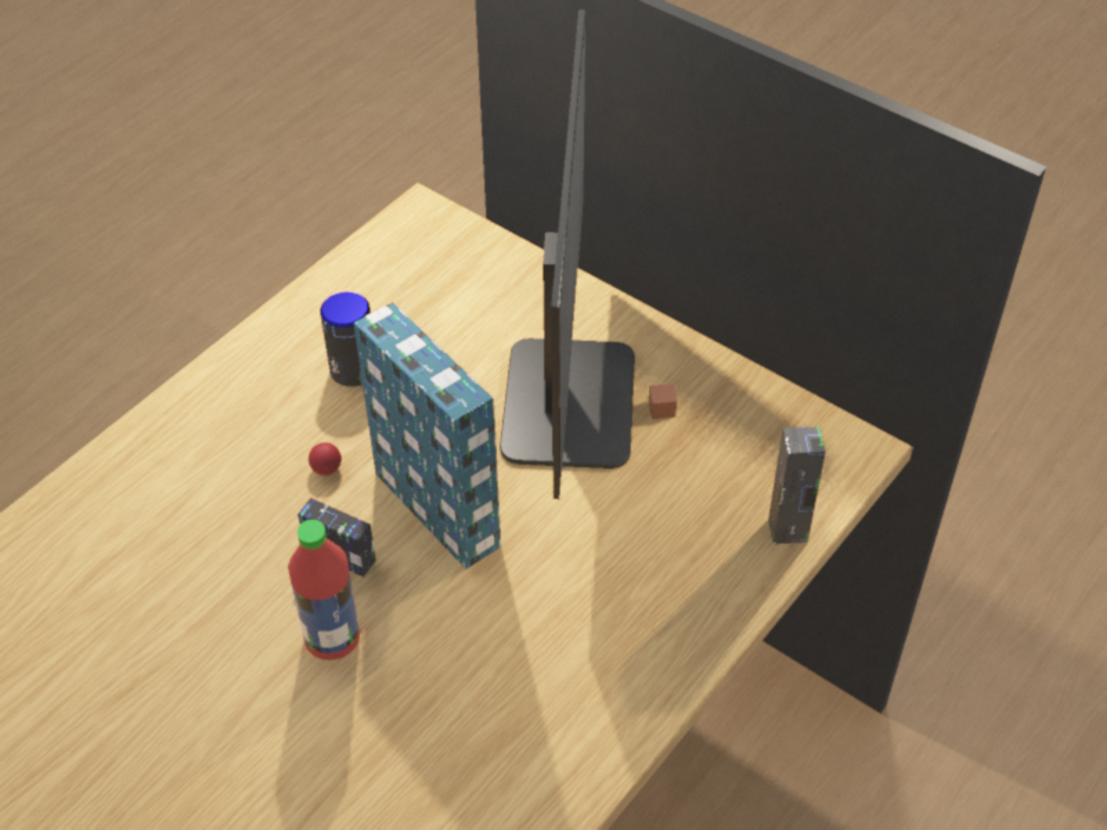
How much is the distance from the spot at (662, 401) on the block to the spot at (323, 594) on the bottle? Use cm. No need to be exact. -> about 55 cm
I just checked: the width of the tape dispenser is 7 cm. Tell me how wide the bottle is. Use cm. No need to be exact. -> about 6 cm
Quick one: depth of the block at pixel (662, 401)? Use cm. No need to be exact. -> about 207 cm
